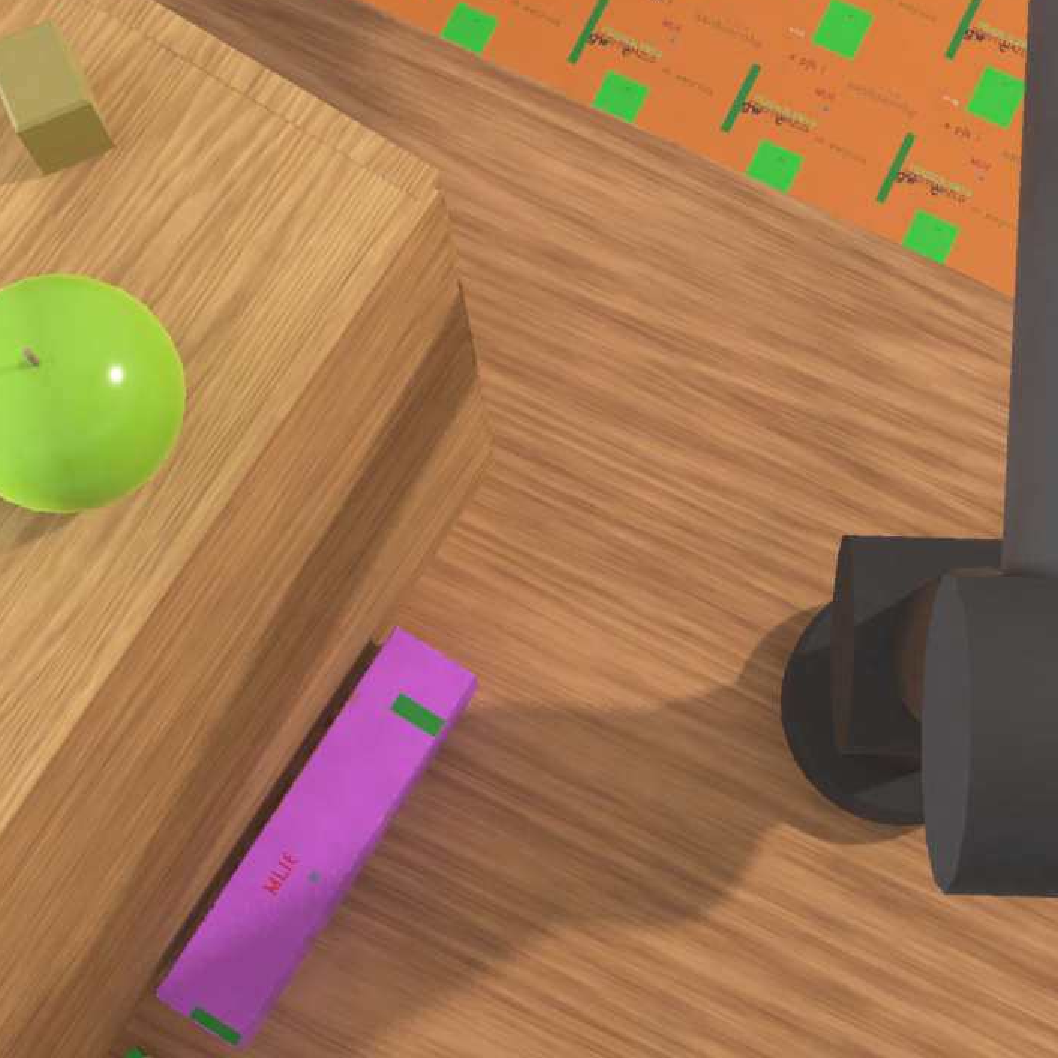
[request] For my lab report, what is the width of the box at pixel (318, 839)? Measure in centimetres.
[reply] The true width of the box at pixel (318, 839) is 4.9 centimeters.
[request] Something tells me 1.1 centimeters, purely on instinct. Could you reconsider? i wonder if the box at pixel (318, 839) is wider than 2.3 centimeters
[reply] yes
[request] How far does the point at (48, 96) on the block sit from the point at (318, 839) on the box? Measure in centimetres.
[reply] Taking depth into account, the point at (318, 839) on the box and the point at (48, 96) on the block are 44.2 centimeters apart.
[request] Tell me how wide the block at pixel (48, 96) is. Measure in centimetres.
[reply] The physical width of the block at pixel (48, 96) comes out to 2.6 centimeters.
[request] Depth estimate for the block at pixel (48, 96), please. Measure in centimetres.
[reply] The depth at the block at pixel (48, 96) is 69.5 centimeters.
